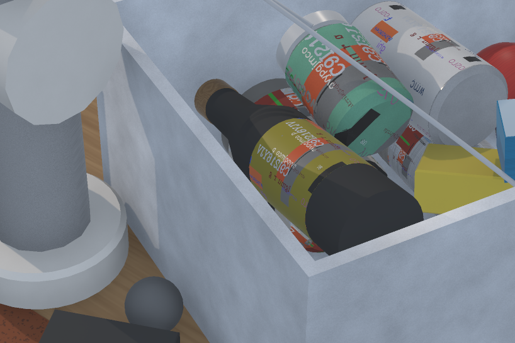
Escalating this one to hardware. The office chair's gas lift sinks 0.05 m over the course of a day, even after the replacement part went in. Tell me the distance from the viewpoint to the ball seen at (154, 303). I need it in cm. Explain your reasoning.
True size ≈ 3.9 cm
Edge pixels: (125, 296), (182, 307)
Apparent size = √((182 - 125)² + (307 - 296)²) = 58 px
Focal length ≈ 1390 px
Depth = focal length · true size / apparent size = 1390 · 3.9 / 58 = 93.5 cm
